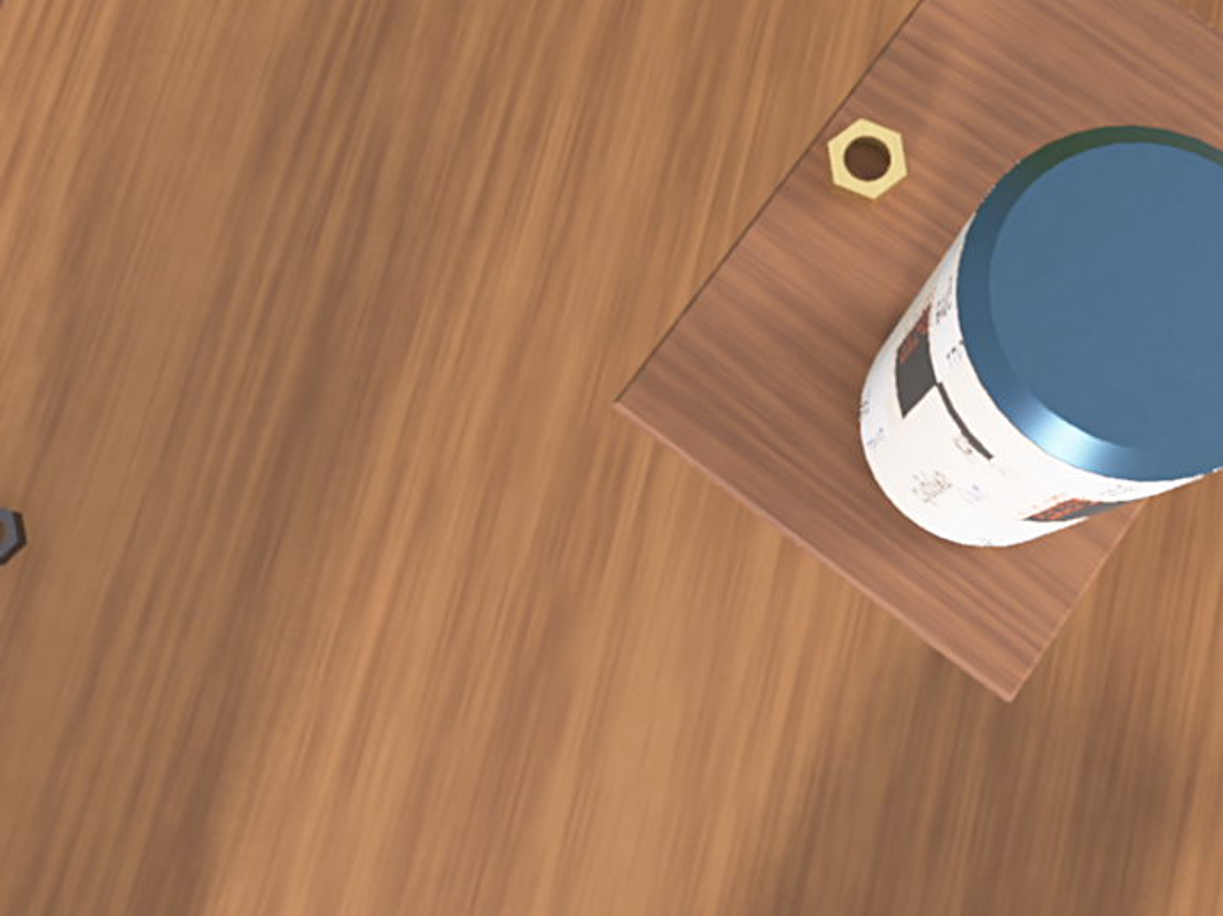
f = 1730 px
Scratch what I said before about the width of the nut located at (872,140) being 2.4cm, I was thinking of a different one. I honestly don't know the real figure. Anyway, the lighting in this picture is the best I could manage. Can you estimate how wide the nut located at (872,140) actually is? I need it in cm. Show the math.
Depth ≈ 38.2 cm
Endpoints: (828, 149), (902, 178)
Size in pixels = √((902 − 828)² + (178 − 149)²) = 79 px
Physical size = depth × size in pixels ÷ focal length = 38.2 × 79 ÷ 1730 = 1.7 cm
